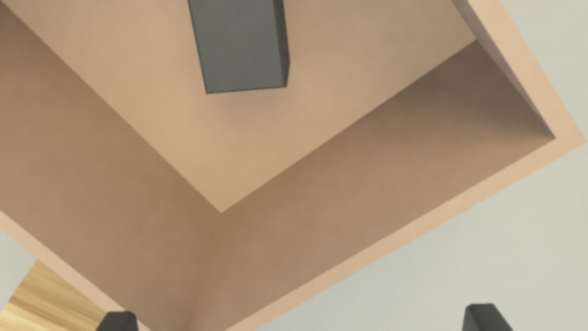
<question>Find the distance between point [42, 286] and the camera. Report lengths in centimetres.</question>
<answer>20.4</answer>
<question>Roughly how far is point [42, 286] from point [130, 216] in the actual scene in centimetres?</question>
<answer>7.1</answer>
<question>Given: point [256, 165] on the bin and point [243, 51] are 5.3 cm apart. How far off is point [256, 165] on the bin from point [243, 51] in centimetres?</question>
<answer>5.3</answer>
